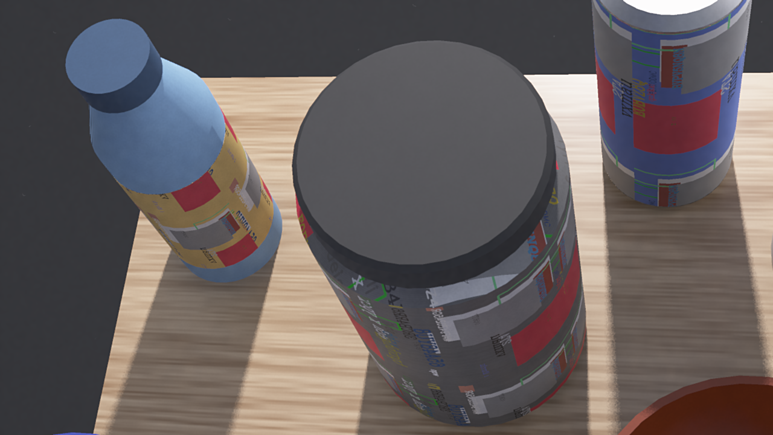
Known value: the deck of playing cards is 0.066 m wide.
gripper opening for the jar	0.084 m
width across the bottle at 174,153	0.047 m
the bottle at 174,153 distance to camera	0.446 m
